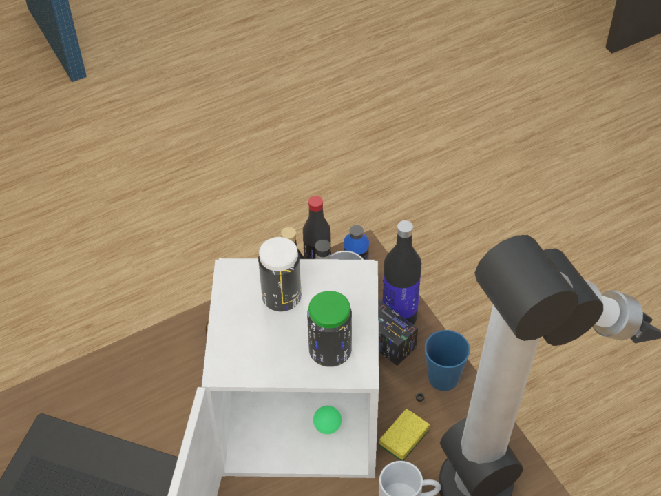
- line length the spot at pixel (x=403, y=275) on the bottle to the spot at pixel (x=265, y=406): 0.38 metres
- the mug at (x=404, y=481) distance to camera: 2.18 metres
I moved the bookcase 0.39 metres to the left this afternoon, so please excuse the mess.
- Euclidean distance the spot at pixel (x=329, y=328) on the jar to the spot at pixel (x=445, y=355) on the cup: 0.52 metres
